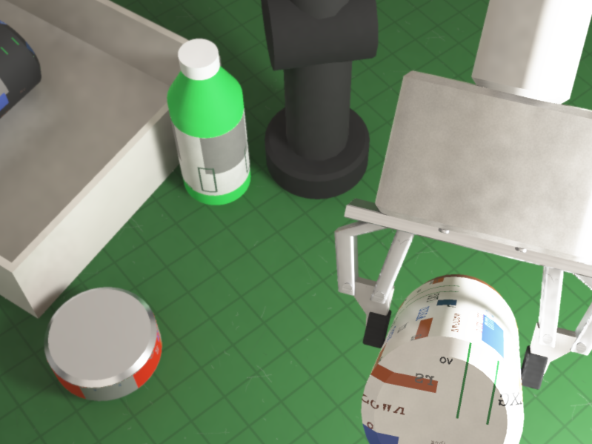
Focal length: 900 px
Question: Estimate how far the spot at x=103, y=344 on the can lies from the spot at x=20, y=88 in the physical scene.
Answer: 27.1 centimeters

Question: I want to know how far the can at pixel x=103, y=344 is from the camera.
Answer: 69.3 centimeters

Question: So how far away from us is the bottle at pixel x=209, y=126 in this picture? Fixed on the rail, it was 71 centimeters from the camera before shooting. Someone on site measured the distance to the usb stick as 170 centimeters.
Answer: 71 centimeters

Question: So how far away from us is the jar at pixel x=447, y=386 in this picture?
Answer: 34.4 centimeters

